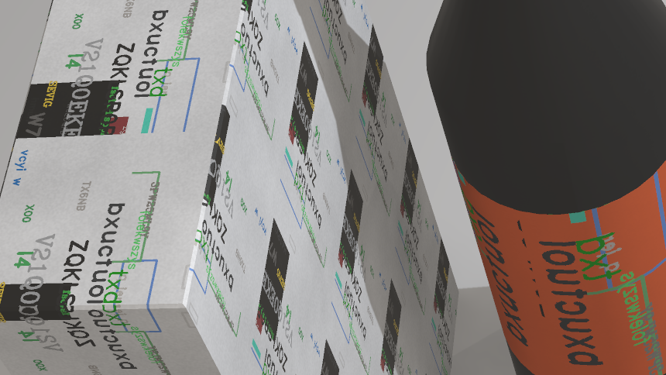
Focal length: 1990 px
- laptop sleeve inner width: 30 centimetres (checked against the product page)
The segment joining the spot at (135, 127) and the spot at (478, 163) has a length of 14 centimetres.
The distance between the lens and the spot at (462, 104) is 60 centimetres.
